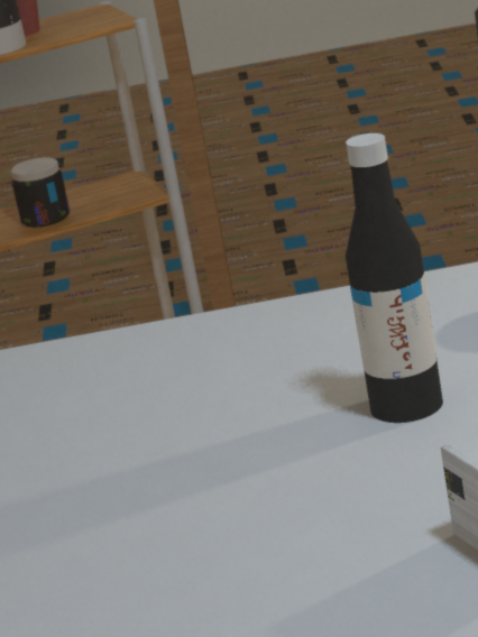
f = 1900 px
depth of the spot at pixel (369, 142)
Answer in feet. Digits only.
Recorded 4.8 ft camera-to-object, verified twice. 4.8
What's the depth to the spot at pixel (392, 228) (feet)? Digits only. 4.9
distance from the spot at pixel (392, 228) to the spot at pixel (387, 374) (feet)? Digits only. 0.4
